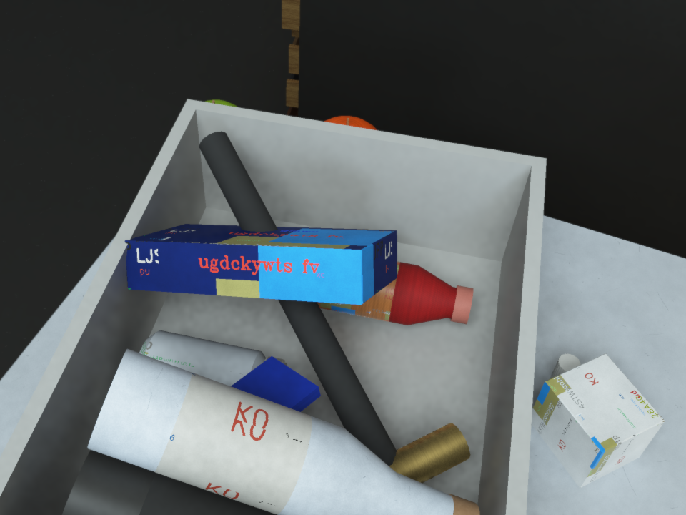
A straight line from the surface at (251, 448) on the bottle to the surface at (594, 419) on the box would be 26 cm long.
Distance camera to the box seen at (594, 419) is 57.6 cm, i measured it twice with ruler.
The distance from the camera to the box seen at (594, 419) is 57.6 cm.
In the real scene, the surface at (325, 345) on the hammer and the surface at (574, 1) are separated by 54.1 cm, point to point.
